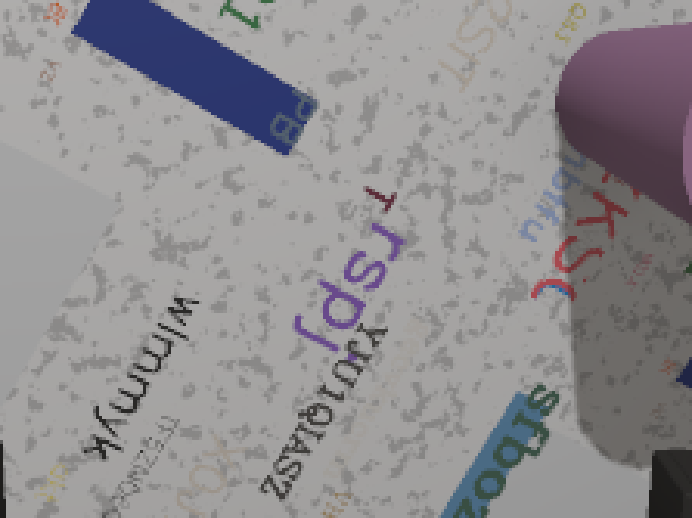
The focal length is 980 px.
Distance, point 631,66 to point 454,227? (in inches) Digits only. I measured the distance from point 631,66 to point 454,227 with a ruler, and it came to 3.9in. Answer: 3.9
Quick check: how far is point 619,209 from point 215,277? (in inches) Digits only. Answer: 6.6
